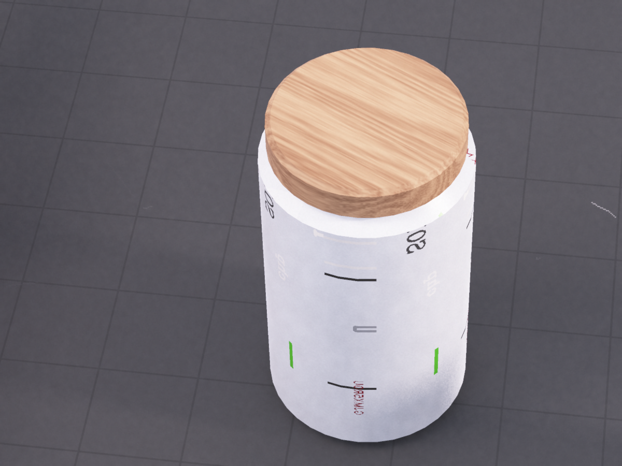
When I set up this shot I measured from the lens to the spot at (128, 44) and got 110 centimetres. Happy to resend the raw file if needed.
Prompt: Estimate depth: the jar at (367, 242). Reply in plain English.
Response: The jar at (367, 242) has a depth from the camera of 83.5 centimetres.

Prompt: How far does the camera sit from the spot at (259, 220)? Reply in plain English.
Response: The distance from the camera to the spot at (259, 220) is 102.4 centimetres.

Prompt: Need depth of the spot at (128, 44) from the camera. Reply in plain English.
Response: The spot at (128, 44) sits 110 centimetres from the camera.

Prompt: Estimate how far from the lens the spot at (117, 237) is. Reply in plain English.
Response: The distance from the camera to the spot at (117, 237) is 102 centimetres.

